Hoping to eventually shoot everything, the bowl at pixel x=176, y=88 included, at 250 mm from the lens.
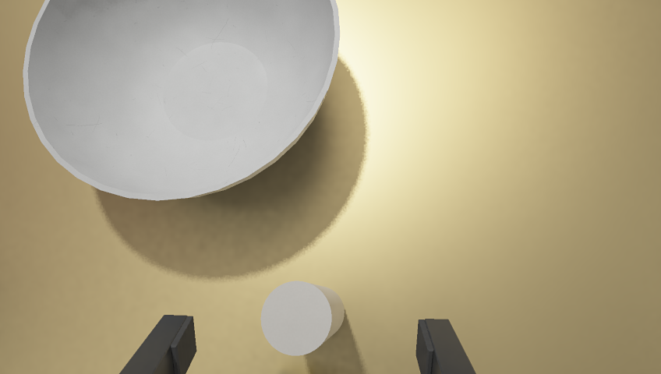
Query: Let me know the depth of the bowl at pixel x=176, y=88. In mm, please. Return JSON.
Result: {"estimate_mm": 304}
